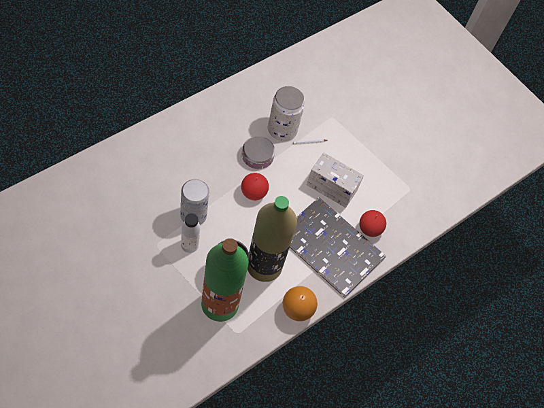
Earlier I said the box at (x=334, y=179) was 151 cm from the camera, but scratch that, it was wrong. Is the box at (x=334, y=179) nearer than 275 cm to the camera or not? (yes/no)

yes

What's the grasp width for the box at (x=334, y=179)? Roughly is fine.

approx. 12 cm

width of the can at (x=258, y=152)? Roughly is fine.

approx. 8 cm

